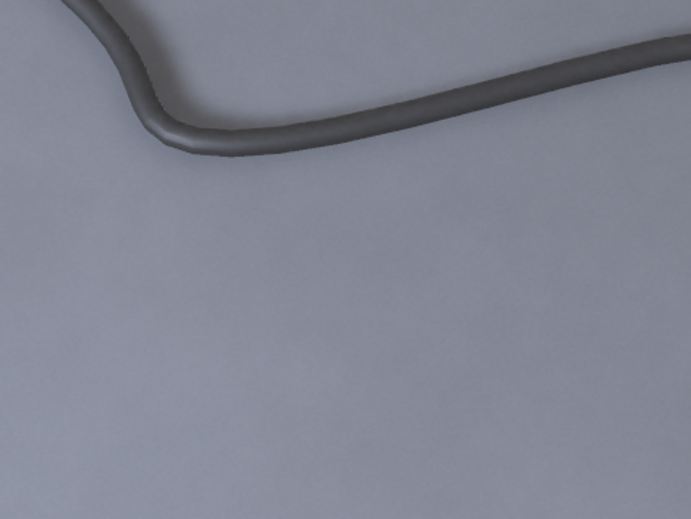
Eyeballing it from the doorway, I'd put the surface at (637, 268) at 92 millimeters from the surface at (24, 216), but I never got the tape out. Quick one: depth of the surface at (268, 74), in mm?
447
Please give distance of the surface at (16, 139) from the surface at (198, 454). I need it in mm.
81
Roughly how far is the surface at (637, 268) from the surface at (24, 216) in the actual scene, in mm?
121
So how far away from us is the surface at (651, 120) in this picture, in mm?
444
